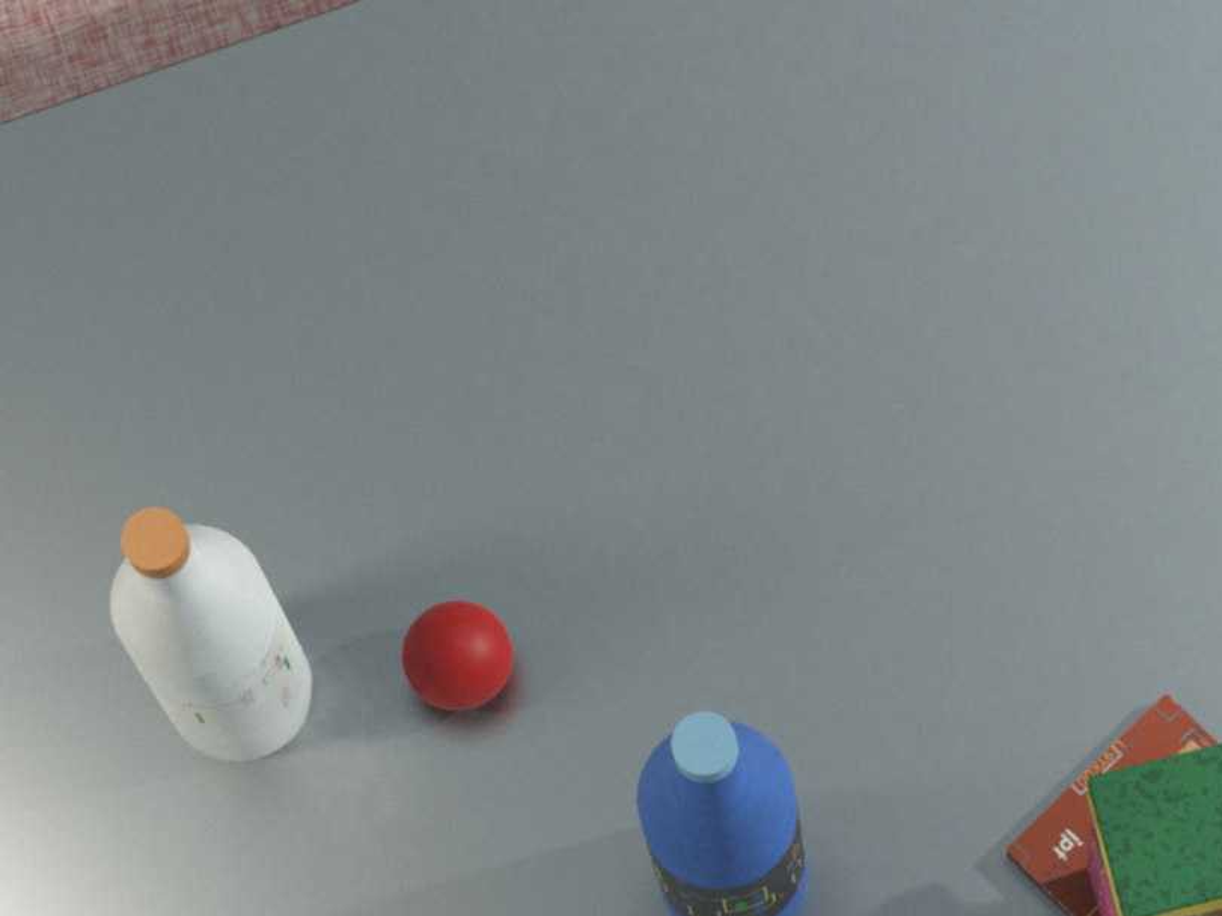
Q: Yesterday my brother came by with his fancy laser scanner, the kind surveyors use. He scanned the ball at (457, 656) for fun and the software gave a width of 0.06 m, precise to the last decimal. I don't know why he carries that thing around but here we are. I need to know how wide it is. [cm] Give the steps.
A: Actual size = 6.0 cm (your figure)
No estimate is needed, so the answer is 6.0 cm.
